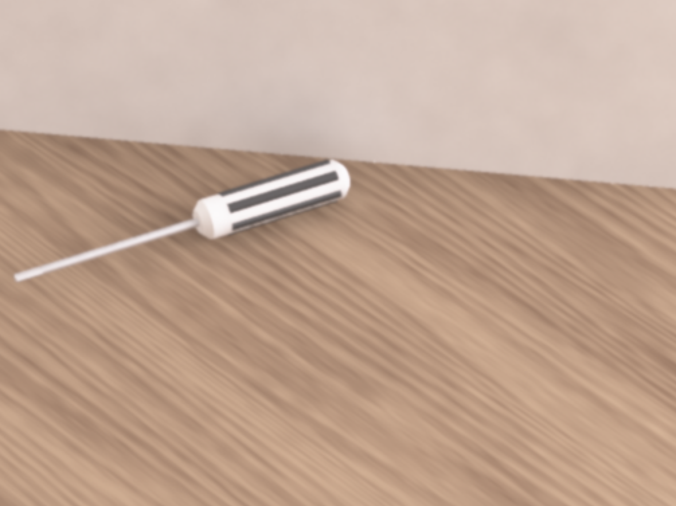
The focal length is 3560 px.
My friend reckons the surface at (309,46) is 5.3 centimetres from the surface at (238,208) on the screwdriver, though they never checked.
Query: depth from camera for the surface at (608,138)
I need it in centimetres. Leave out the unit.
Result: 129.6
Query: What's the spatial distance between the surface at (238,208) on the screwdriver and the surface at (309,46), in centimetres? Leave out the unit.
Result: 6.5
